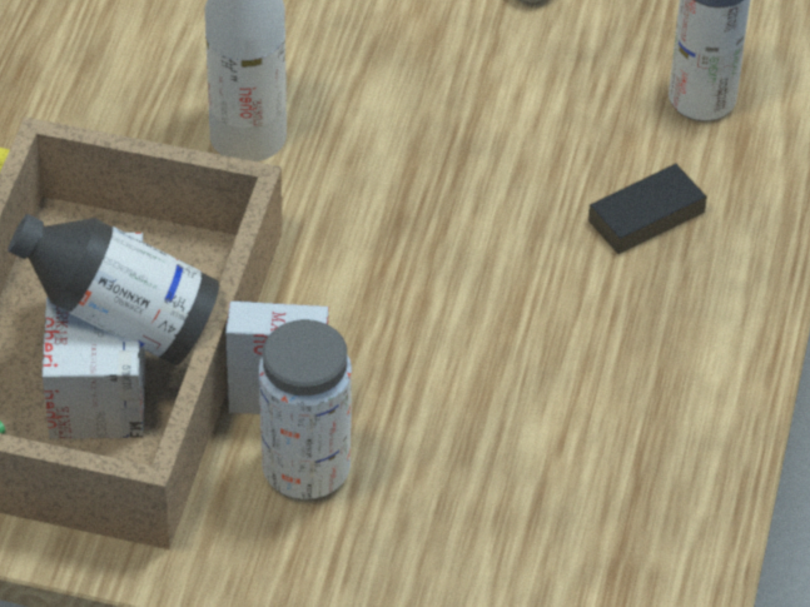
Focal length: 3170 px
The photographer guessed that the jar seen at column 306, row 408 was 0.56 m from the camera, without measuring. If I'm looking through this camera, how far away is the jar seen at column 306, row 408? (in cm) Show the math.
Physical size ≈ 6.1 cm
Opposite edges: (261, 408), (349, 408)
Size in the image = 349 - 261 = 88 px
Depth = focal length · physical size / size in the image = 3170 · 6.1 / 88 = 219.7 cm
